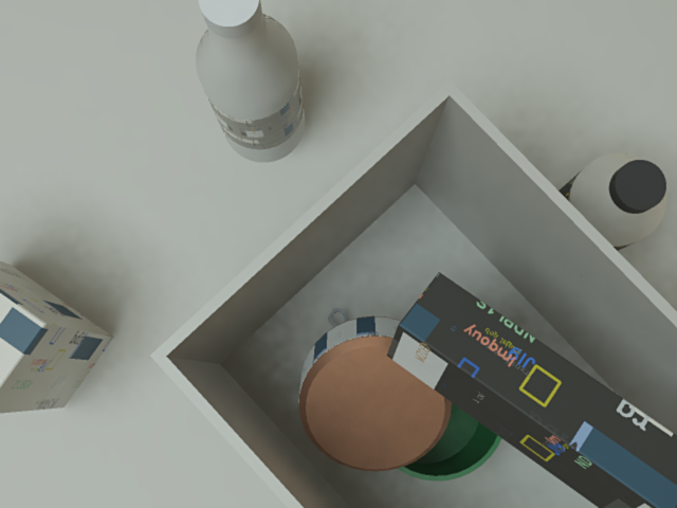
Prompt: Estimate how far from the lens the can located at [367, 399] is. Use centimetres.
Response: About 53.3 cm from the camera.

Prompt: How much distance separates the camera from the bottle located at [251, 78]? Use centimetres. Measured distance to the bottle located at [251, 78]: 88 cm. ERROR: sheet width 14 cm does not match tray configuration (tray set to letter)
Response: It's 88 cm away.

